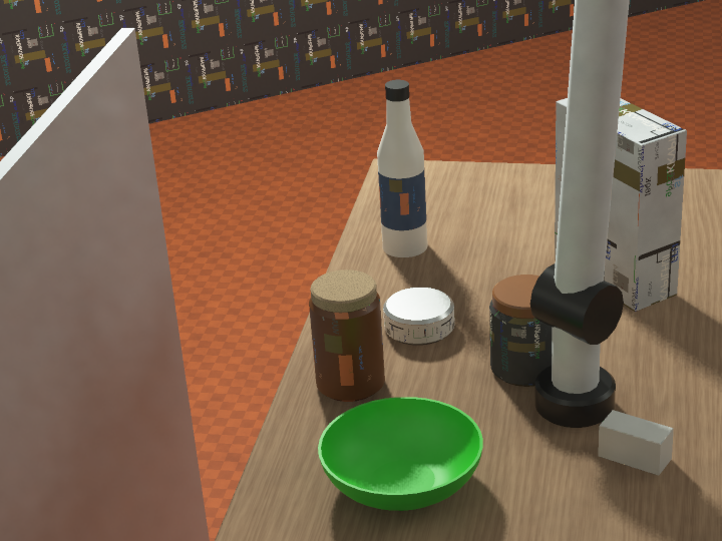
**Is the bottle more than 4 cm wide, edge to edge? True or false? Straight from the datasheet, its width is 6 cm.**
True.

